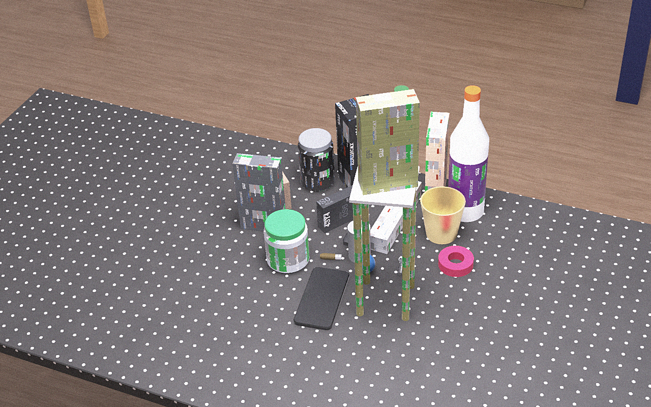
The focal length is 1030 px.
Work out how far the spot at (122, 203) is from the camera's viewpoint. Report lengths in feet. 7.2
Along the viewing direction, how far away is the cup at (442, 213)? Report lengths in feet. 6.9
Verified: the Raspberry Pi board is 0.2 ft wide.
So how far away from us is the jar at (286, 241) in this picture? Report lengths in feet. 6.5
